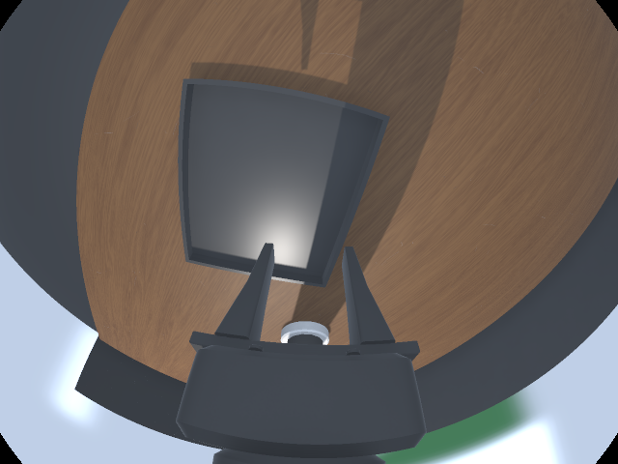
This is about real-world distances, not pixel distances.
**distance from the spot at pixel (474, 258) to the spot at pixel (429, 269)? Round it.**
9 centimeters

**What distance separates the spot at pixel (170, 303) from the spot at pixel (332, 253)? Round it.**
32 centimeters

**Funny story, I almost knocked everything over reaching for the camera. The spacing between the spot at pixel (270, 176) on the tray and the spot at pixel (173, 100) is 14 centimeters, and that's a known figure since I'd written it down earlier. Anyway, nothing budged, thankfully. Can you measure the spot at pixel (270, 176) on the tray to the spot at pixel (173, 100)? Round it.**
14 centimeters

